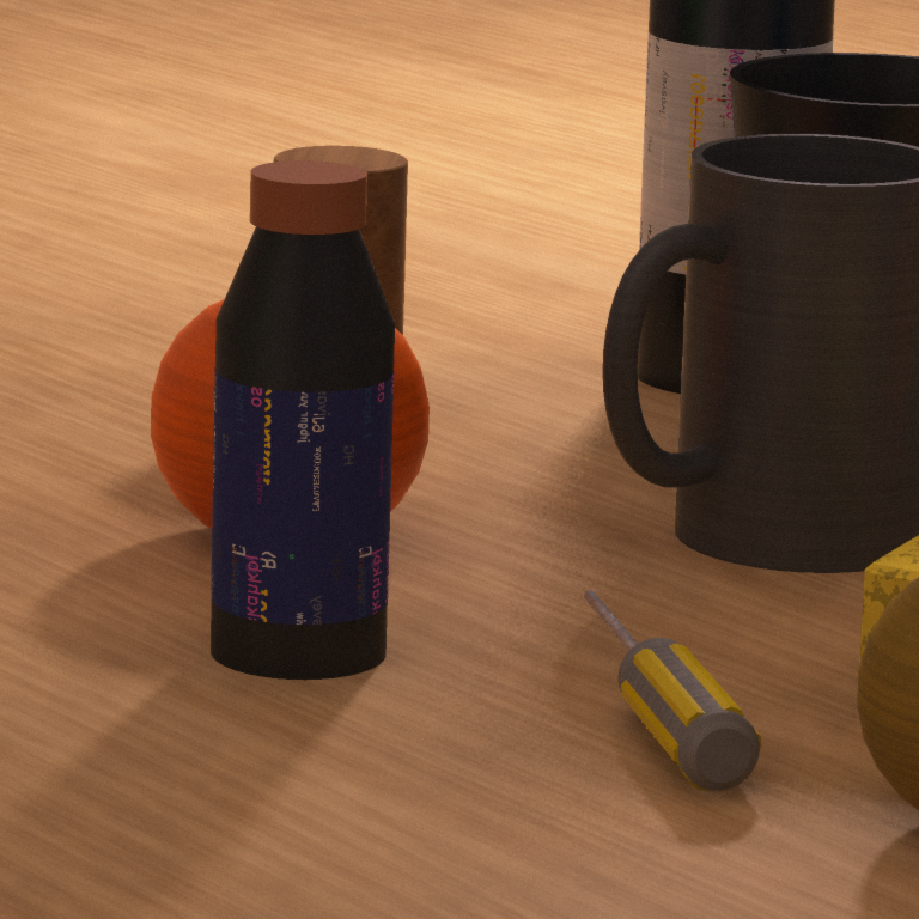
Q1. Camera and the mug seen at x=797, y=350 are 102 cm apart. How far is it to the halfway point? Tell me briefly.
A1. It works out to 51 cm.

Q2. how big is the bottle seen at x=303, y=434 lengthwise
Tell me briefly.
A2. 11 cm.

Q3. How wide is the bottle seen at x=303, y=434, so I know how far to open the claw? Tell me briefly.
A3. 4 cm

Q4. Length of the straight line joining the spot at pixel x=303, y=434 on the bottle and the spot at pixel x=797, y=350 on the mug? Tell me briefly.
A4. It comes to 14 cm.

